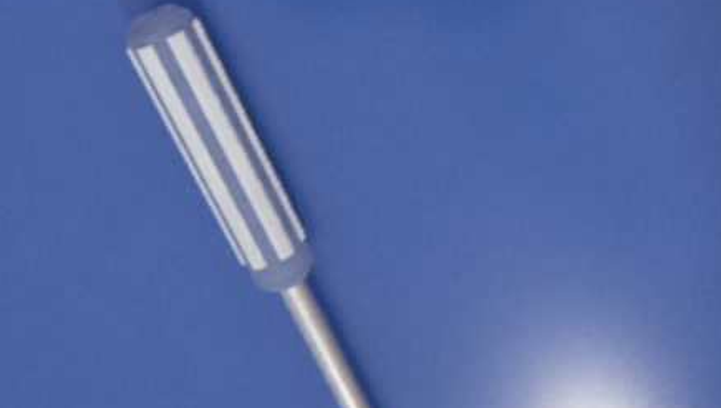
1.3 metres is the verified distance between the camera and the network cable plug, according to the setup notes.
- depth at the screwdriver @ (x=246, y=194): 0.229 metres
